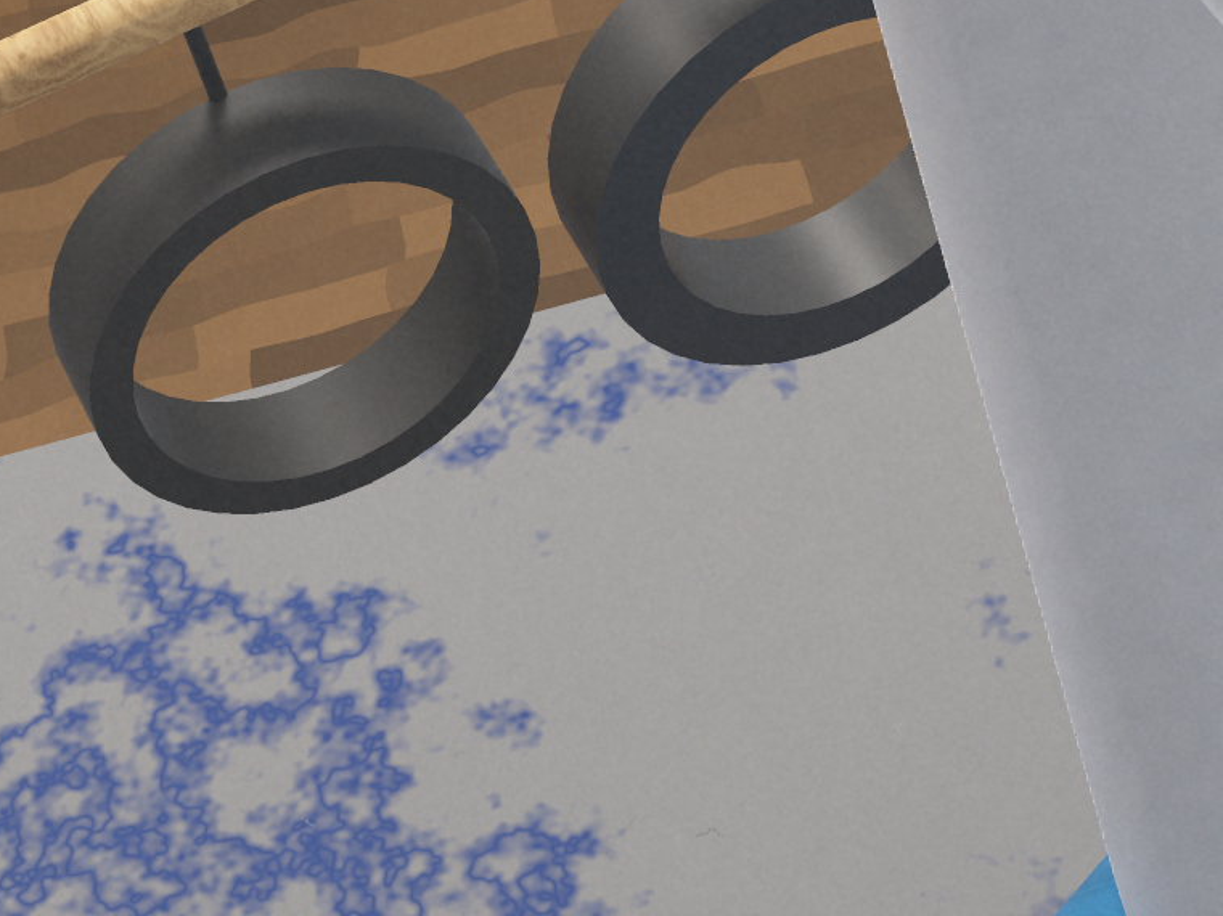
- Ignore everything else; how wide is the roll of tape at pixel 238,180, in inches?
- My estimate is 3.6 in.
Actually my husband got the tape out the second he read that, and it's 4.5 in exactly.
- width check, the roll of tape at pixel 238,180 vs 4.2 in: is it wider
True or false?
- true
